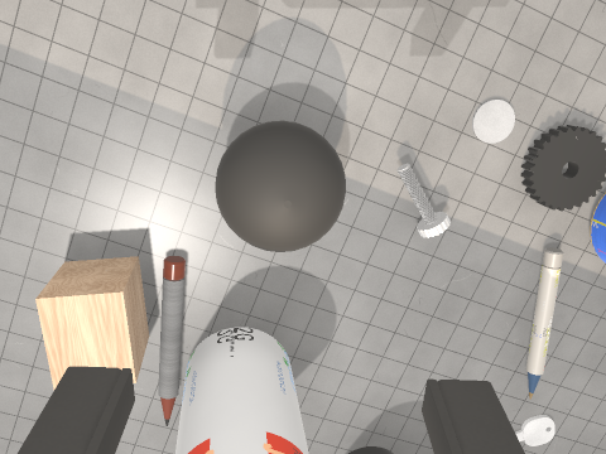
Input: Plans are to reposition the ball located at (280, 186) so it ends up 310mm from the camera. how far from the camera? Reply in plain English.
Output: Seen from the camera, the ball located at (280, 186) lies at a depth of 241mm.
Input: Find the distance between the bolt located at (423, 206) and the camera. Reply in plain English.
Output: The distance from the camera to the bolt located at (423, 206) is 310mm.
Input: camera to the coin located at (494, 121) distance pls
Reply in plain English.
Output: Seen from the camera, the coin located at (494, 121) lies at a depth of 312mm.
